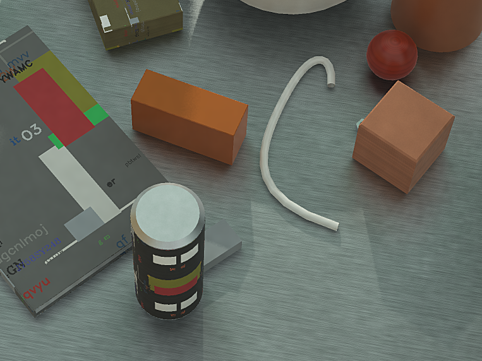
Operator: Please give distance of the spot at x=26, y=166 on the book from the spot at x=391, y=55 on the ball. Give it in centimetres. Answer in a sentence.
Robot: A string stretched from the spot at x=26, y=166 on the book to the spot at x=391, y=55 on the ball would measure 31.6 centimetres.
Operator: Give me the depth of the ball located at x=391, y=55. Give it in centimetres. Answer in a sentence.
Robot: The distance between the lens and the ball located at x=391, y=55 is 116.1 centimetres.
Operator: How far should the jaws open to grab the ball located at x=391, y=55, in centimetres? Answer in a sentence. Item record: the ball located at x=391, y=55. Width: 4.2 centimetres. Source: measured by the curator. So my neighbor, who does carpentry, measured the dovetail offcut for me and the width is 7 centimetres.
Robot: The width across the ball located at x=391, y=55 works out to 4.2 centimetres.
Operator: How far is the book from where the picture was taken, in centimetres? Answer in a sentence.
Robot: The camera depth at the book is 115.1 centimetres.
